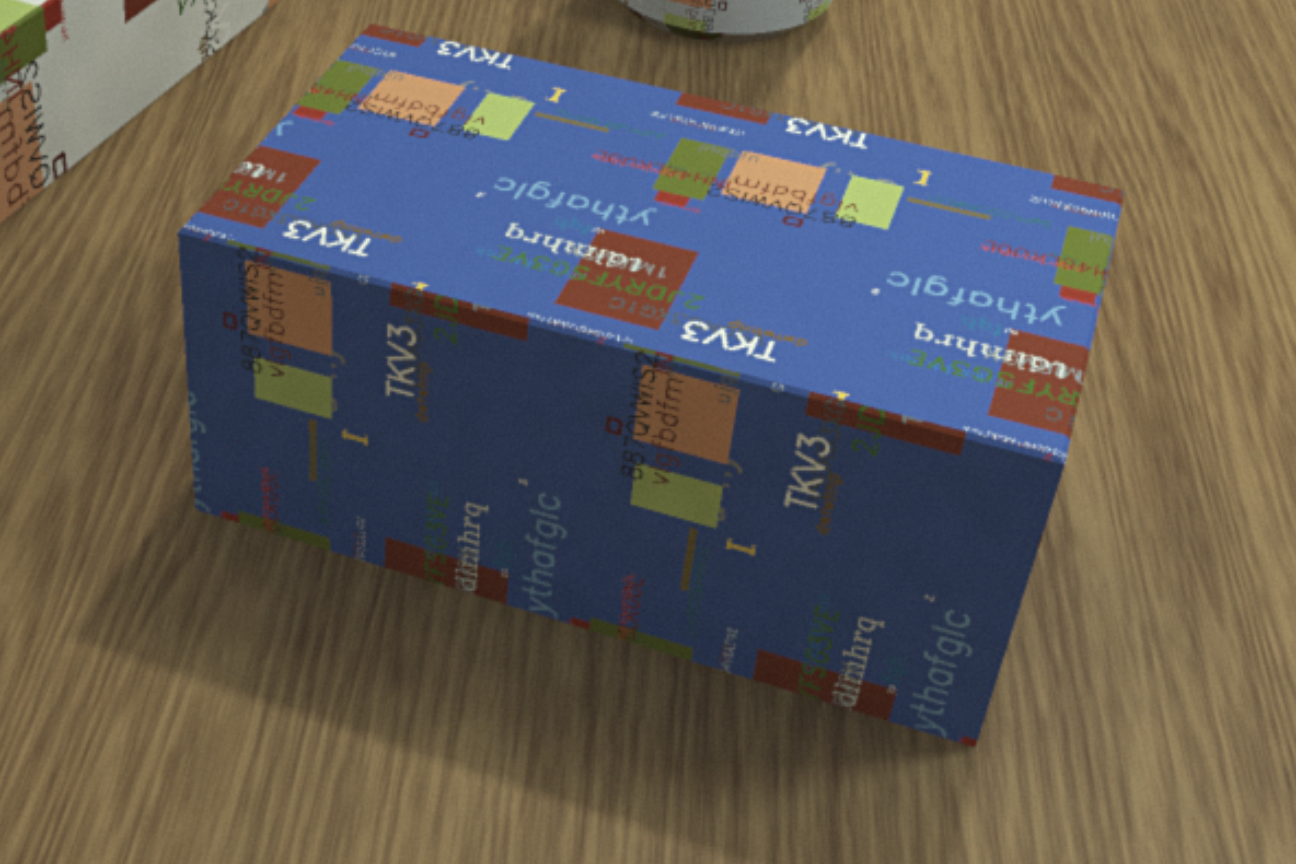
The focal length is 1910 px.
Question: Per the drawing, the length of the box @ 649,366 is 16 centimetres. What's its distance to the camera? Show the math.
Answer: True size ≈ 16.0 cm (given)
Edges: (180, 275), (1060, 471)
Size in the image = √((1060 - 180)² + (471 - 275)²) = 902 px
Depth = focal length × true size / size in the image = 1910 × 16.0 / 902 = 33.9 cm
